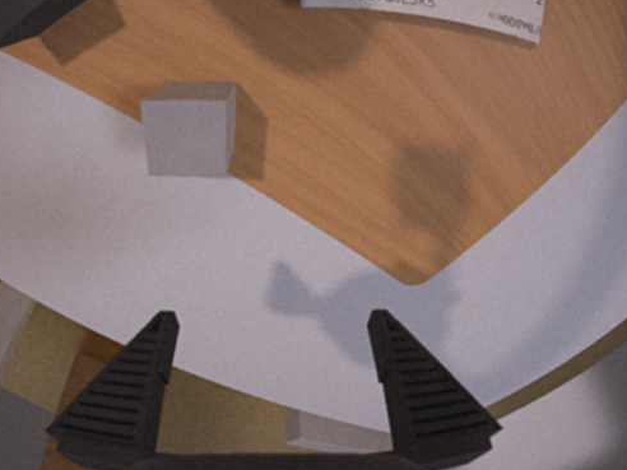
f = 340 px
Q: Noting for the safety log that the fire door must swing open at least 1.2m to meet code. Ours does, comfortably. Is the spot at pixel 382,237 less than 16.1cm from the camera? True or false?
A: false
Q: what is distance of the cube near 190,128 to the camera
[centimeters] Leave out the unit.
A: 12.7
